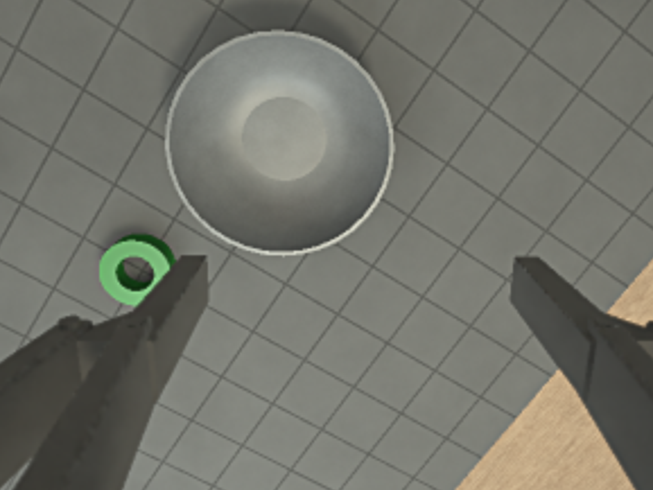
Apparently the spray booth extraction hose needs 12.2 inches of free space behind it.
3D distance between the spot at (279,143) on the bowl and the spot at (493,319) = 10.2 inches
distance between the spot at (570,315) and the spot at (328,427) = 17 inches
